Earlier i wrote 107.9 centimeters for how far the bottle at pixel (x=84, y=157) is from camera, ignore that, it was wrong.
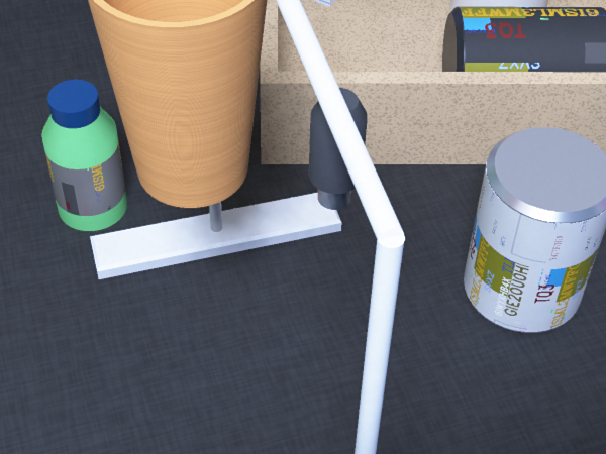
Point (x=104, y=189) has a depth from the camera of 71.5 centimeters.
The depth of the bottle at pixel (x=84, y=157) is 68.8 centimeters.
